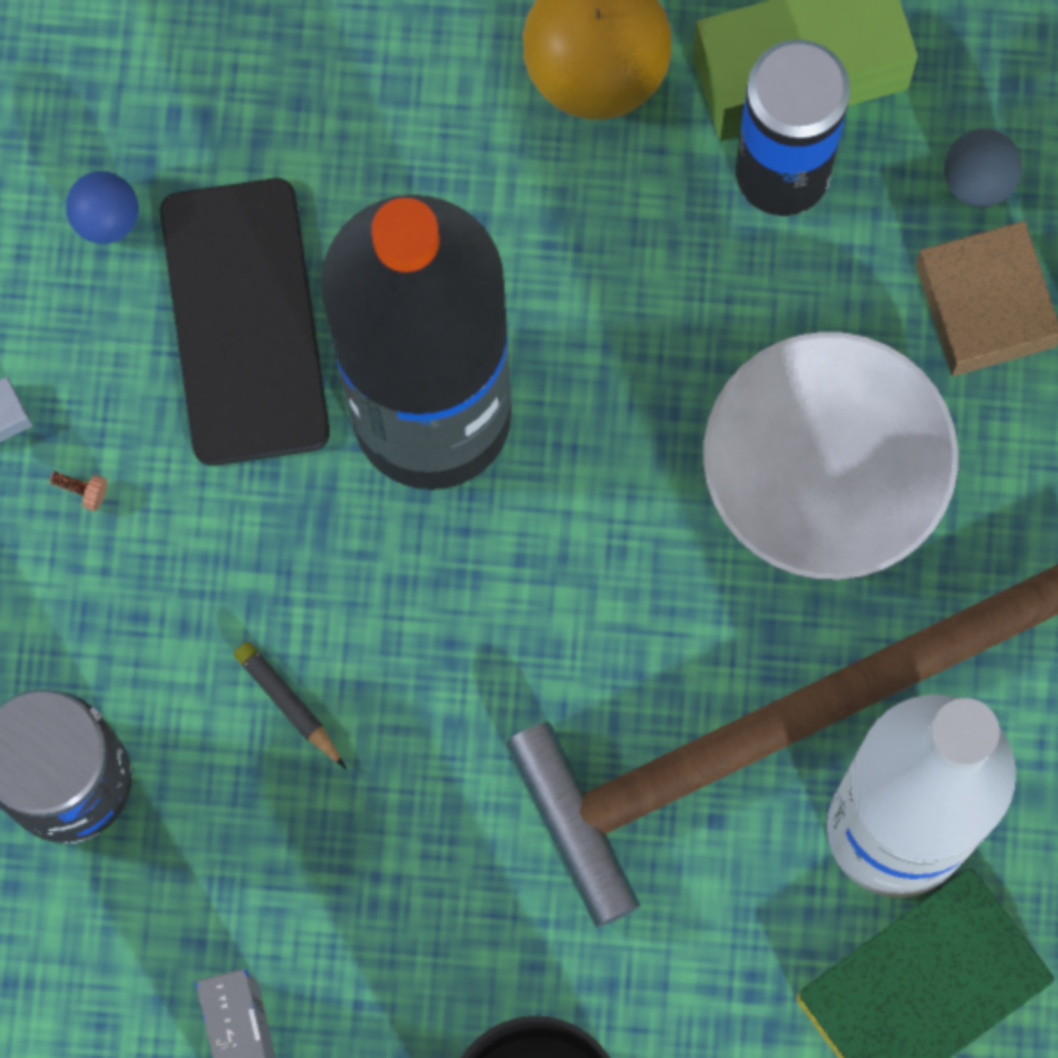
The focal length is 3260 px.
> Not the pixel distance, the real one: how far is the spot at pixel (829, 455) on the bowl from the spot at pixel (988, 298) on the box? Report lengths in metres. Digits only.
0.12
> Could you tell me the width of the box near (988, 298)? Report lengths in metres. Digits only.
0.06
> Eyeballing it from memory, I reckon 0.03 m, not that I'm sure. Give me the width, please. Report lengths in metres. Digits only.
0.06
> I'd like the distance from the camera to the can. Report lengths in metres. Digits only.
1.68
